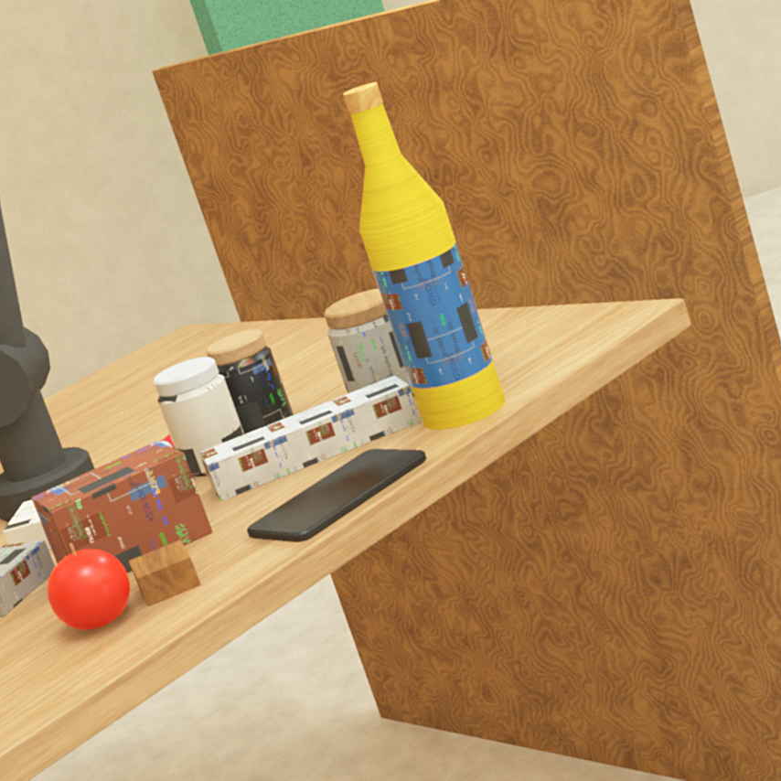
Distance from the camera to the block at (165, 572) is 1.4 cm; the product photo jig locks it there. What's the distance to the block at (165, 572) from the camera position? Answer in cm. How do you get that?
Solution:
1.4 cm can't be right, so I'll go by the picture.
Physical size ≈ 4.5 cm
Edge pixels: (137, 584), (191, 562)
Size in the image = √((191 - 137)² + (584 - 562)²) = 58 px
Focal length ≈ 1760 px
Depth = focal length × physical size / size in the image = 1760 × 4.5 / 58 = 136.6 cm
